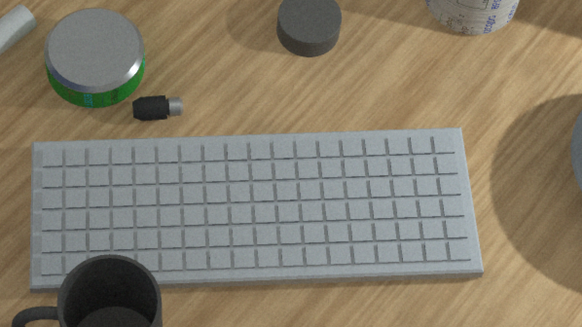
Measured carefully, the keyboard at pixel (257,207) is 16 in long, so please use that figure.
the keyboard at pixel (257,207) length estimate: 16 in
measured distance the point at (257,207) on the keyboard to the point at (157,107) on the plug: 5.5 in
